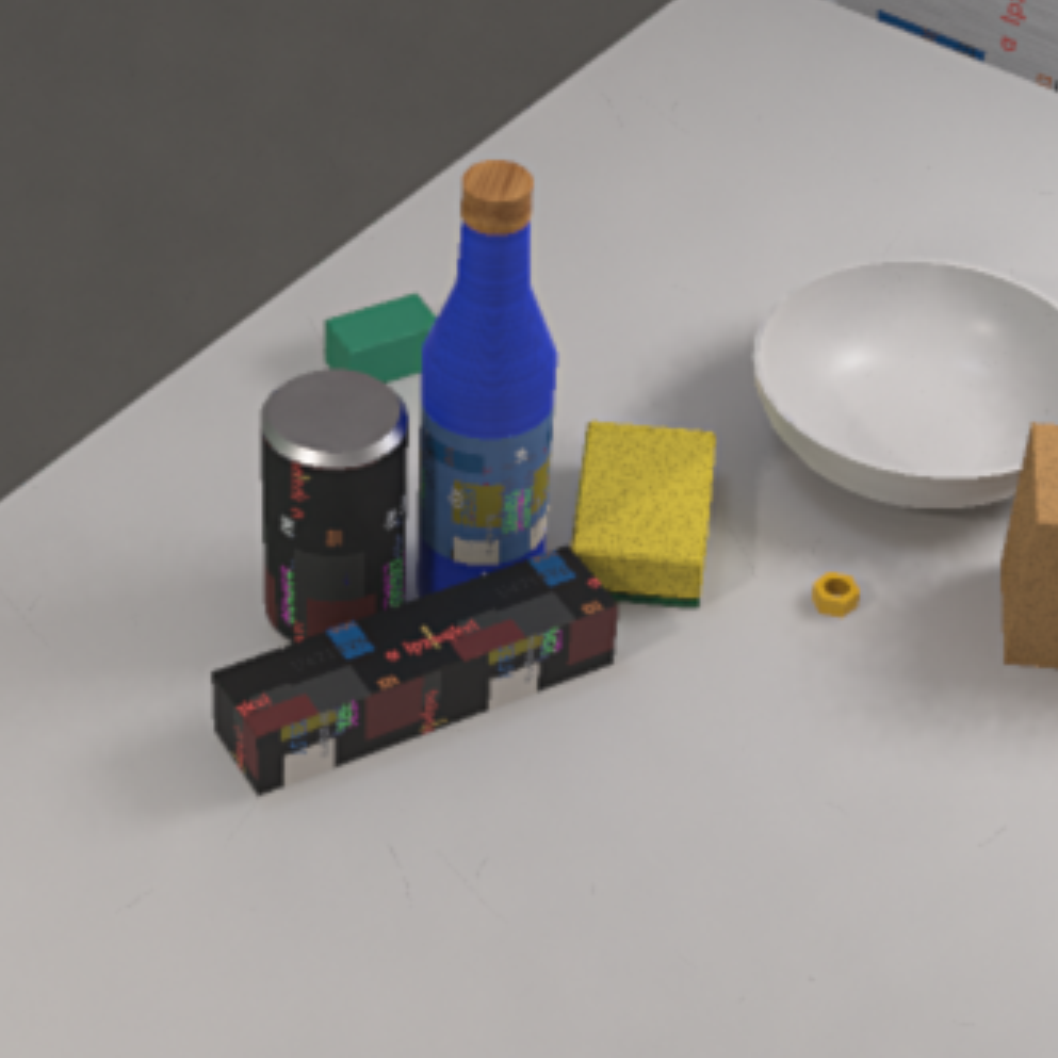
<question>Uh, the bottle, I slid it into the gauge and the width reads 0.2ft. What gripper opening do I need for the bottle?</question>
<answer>0.2ft</answer>
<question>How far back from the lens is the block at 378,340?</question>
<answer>approx. 5.1ft</answer>
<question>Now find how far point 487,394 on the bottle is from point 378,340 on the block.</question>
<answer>approx. 0.8ft</answer>
